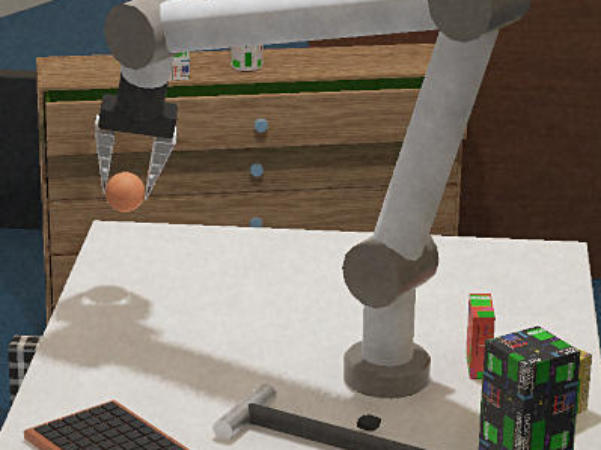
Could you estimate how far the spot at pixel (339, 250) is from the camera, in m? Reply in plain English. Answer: The depth at the spot at pixel (339, 250) is 2.92 meters.
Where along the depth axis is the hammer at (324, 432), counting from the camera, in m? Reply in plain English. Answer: Relative to the camera, the hammer at (324, 432) sits at a depth of 2.37 meters.
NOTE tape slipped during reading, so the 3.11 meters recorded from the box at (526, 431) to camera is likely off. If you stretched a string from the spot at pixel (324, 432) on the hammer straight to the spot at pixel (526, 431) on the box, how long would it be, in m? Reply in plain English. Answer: Going straight from the spot at pixel (324, 432) on the hammer to the spot at pixel (526, 431) on the box covers 0.31 meters.
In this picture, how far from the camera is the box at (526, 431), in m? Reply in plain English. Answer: Seen from the camera, the box at (526, 431) lies at a depth of 2.15 meters.
